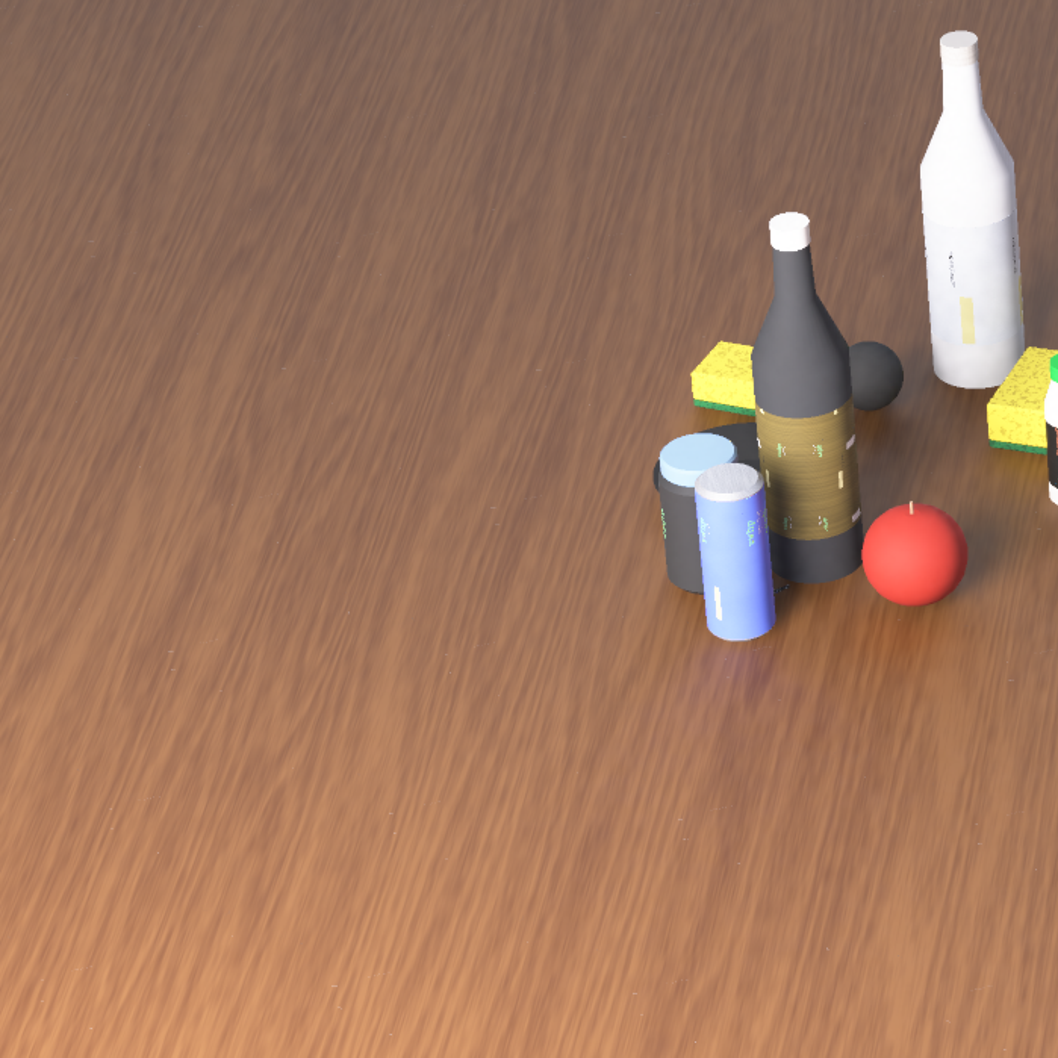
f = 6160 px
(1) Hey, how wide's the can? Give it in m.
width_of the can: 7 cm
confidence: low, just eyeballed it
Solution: Roughly 0.05 meters
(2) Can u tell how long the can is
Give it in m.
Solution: Roughly 0.14 meters
